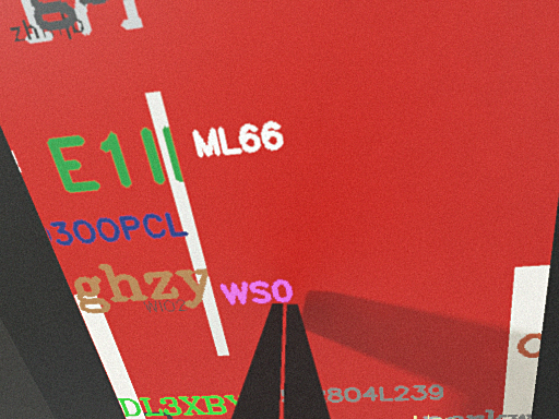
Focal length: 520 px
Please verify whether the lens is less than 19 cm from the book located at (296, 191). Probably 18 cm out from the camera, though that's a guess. yes
